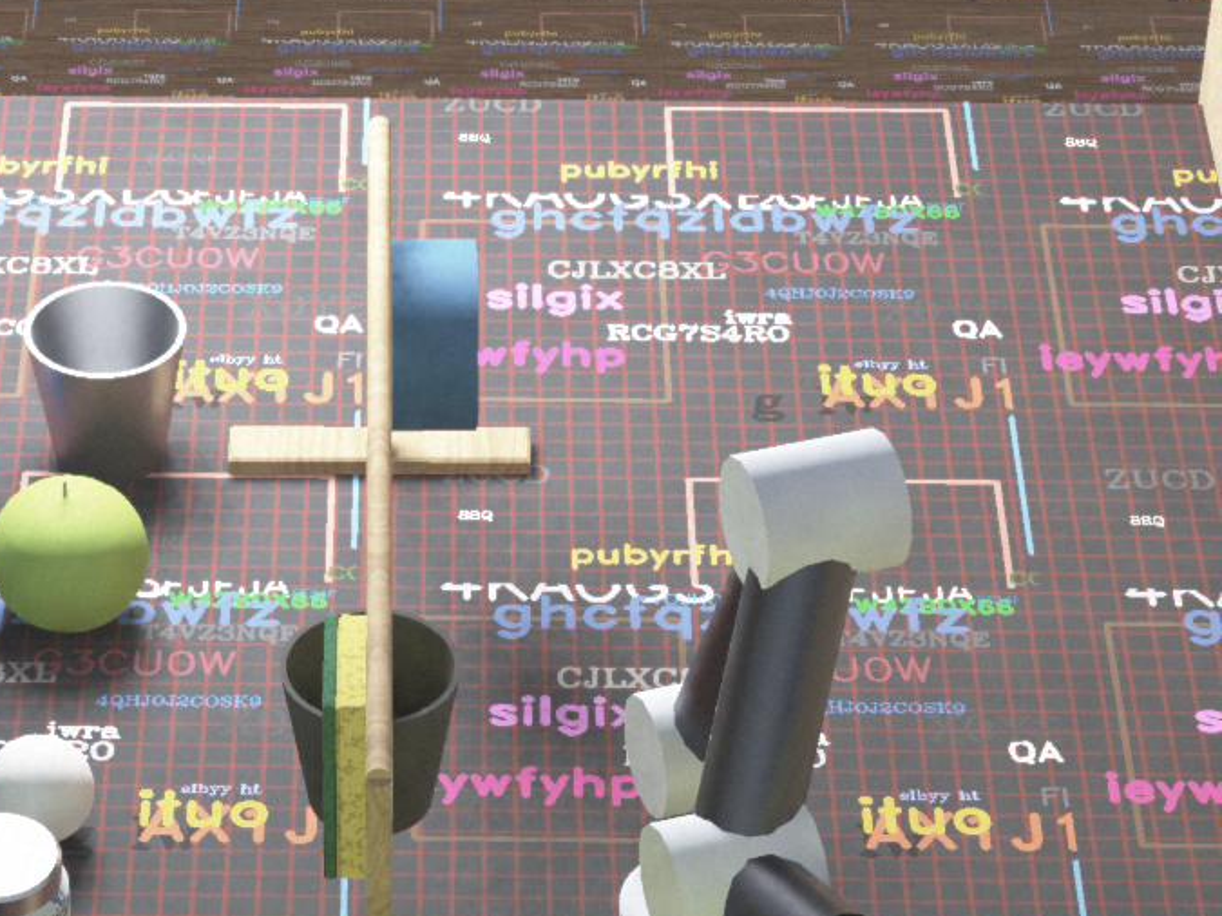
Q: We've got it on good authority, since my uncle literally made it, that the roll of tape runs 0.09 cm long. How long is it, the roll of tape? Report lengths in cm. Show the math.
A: 0.09 cm can't be right, so I'll go by the picture.
Distance ≈ 236.1 cm
Endpoints: (435, 241), (435, 429)
Apparent size = 429 − 241 = 188 px
Focal length ≈ 4780 px
Physical size = distance × apparent size ÷ focal length = 236.1 × 188 ÷ 4780 = 9.3 cm
